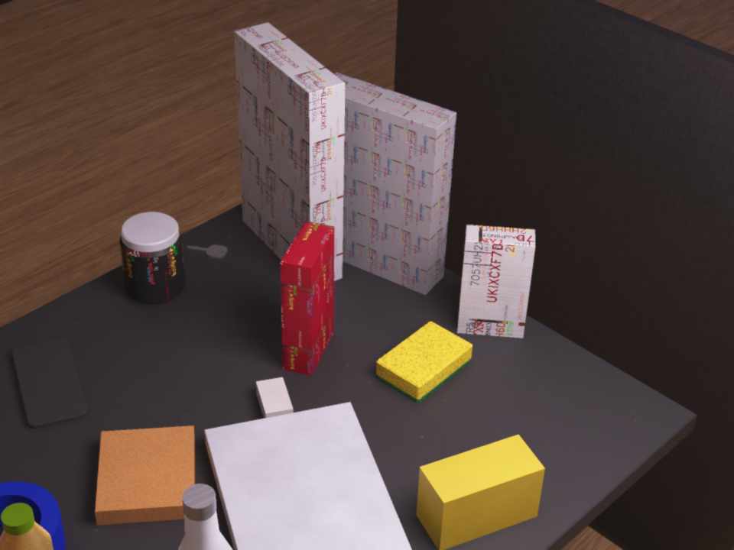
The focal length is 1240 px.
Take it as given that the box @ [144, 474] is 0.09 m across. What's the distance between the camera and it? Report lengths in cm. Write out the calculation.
True span ≈ 9.0 cm, as given
Edges: (97, 478), (194, 472)
Apparent span = √((194 - 97)² + (478 - 472)²) = 97 px
Depth = focal length × true span / apparent span = 1240 × 9.0 / 97 = 115.1 cm
